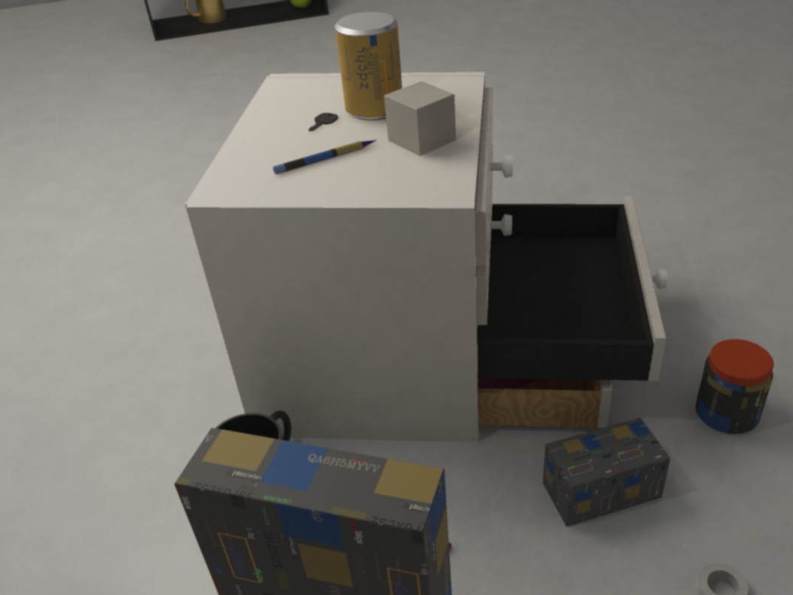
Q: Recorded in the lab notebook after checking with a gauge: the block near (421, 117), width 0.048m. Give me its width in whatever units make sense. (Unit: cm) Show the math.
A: Real span ≈ 4.8 cm, as given
So the width is 4.8 cm.
